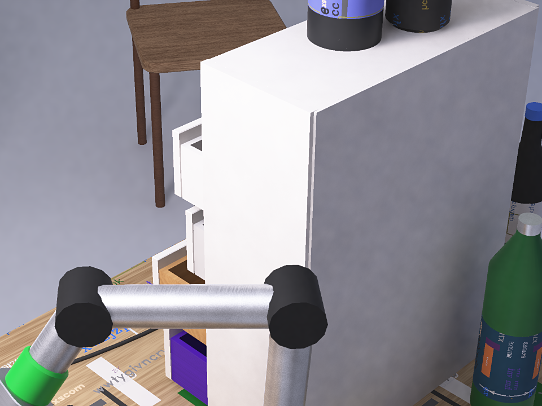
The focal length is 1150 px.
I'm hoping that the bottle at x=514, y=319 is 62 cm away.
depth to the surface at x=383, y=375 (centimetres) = 151.6
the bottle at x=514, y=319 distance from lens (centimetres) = 148.7
